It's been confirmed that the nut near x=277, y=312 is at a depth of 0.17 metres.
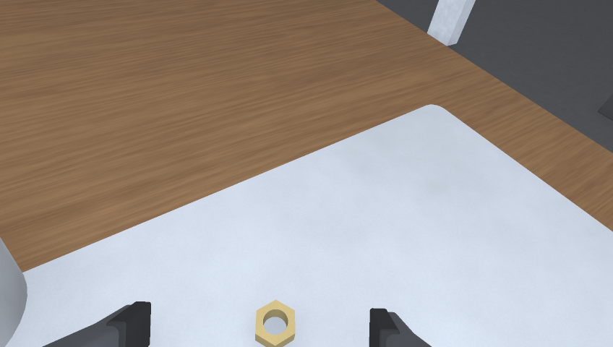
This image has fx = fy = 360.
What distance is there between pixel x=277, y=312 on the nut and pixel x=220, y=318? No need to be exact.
0.03 metres
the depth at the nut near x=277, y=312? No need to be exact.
0.17 metres
